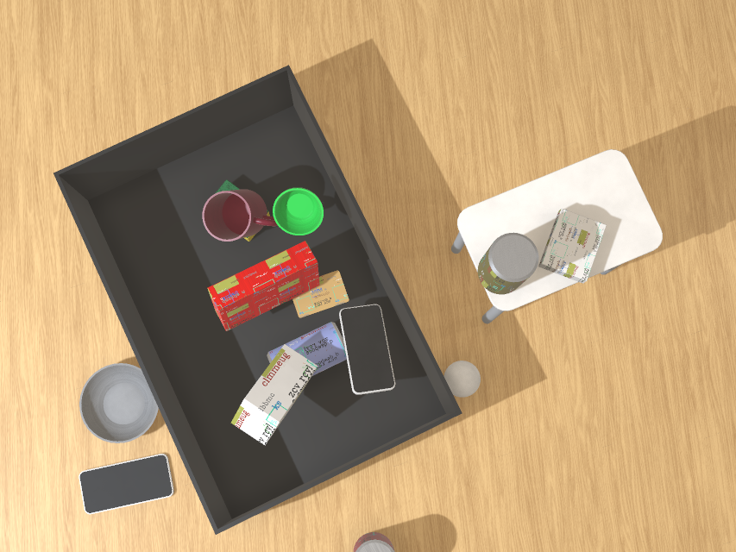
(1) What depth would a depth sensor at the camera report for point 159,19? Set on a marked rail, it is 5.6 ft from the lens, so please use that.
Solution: It's 5.6 ft, as stated.
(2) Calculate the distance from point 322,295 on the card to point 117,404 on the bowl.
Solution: It comes to 1.3 ft.
